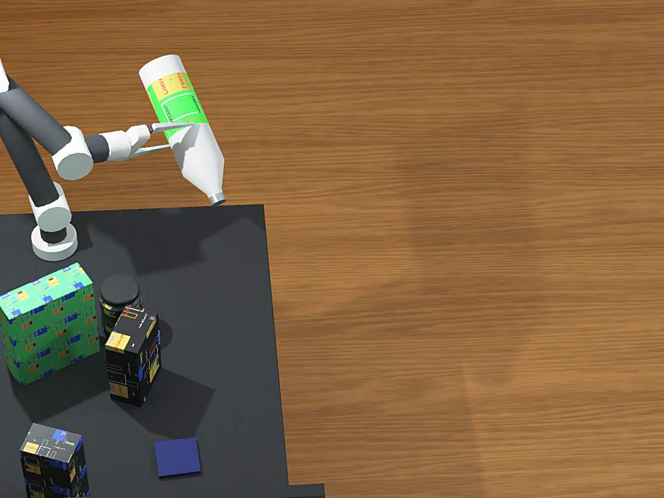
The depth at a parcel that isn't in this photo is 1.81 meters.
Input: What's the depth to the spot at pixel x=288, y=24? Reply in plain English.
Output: The range from the camera to the spot at pixel x=288, y=24 is 4.74 meters.
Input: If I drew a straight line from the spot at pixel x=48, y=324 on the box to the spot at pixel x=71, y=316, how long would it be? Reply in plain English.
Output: The straight-line distance between the spot at pixel x=48, y=324 on the box and the spot at pixel x=71, y=316 is 0.05 meters.
